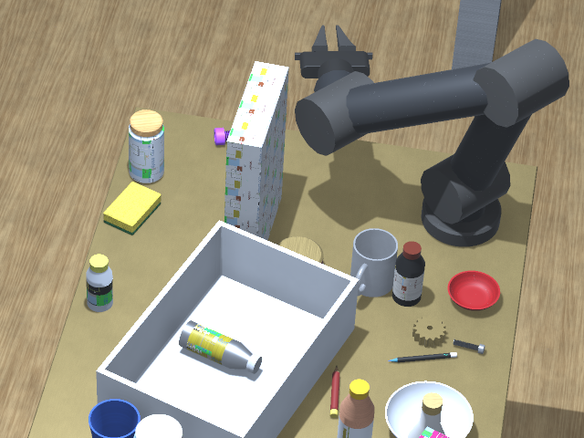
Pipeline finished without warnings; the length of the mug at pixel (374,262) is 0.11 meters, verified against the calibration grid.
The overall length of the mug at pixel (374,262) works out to 0.11 meters.
